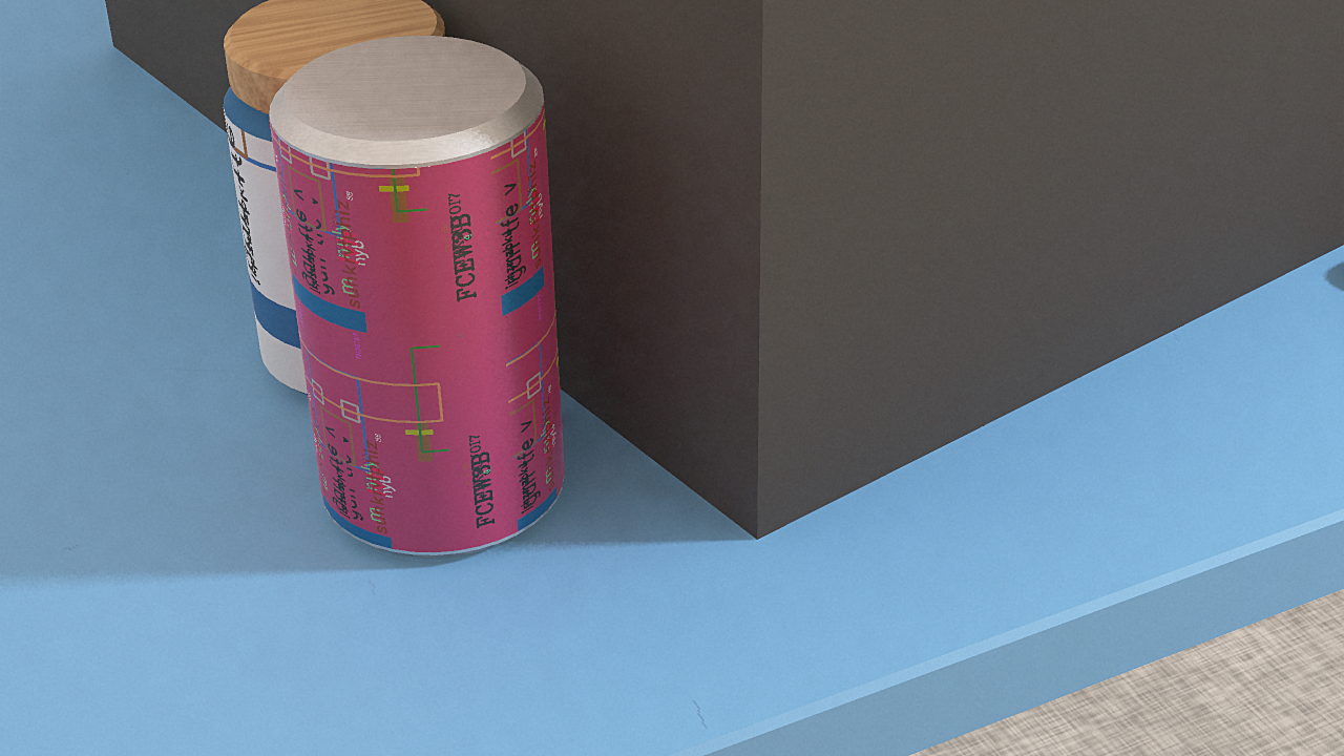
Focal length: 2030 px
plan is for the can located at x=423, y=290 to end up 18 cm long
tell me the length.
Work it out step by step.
Distance from the camera ≈ 51.8 cm
Opposite edges: (396, 37), (468, 553)
Apparent size = √((468 - 396)² + (553 - 37)²) = 521 px
True size = distance from the camera × apparent size / focal length = 51.8 × 521 / 2030 = 13.3 cm
